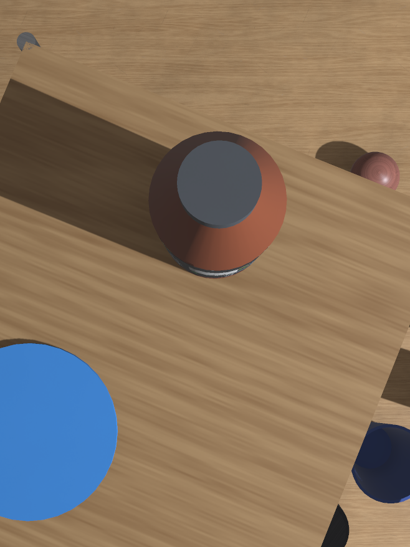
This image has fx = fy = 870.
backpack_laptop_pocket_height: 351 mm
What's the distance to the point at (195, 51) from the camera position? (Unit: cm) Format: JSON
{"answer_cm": 101.5}
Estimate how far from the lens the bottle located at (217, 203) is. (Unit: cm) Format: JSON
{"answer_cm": 30.5}
